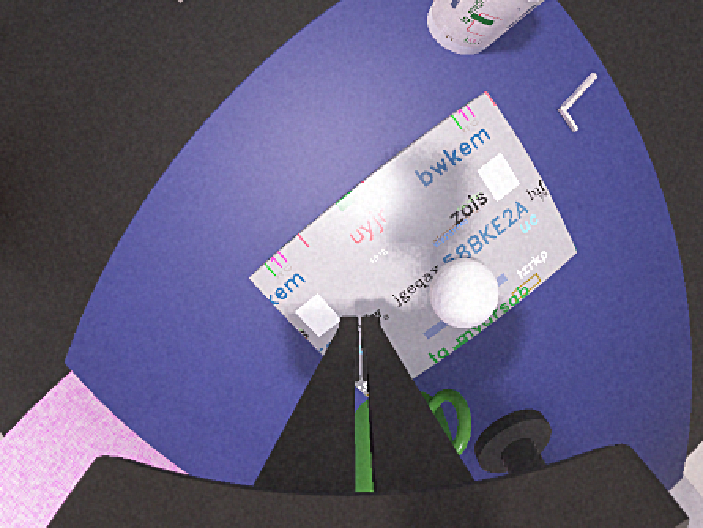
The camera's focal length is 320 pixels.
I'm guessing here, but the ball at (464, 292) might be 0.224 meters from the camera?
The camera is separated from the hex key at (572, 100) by 0.185 meters.
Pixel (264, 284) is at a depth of 0.206 meters.
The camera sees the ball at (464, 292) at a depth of 0.164 meters.
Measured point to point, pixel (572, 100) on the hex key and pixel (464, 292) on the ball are 0.187 meters apart.
